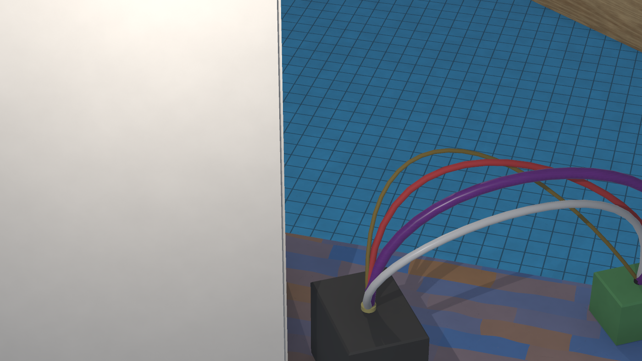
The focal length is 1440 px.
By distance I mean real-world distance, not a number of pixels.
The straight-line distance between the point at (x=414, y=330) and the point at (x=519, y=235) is 6 ft.
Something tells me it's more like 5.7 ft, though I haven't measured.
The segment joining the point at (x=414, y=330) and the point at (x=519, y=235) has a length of 6 ft.
